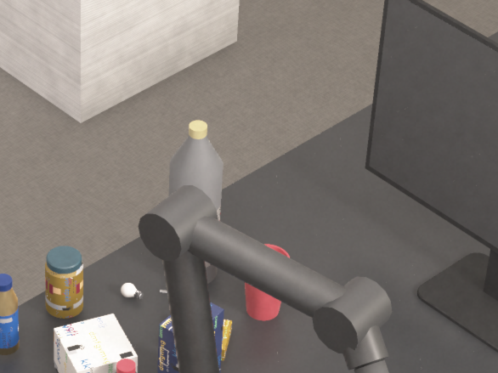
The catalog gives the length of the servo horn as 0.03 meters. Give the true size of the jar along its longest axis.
The span of the jar along its longest direction is 0.12 meters.
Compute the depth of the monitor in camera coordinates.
Measured from the camera, the monitor is 3.4 meters away.
